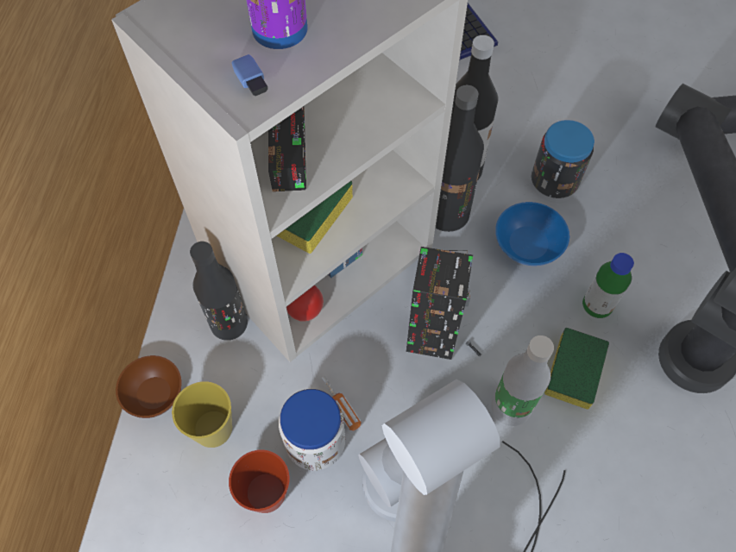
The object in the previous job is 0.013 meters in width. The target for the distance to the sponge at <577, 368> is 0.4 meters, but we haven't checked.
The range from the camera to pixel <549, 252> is 1.279 meters.
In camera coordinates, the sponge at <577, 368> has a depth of 1.157 meters.
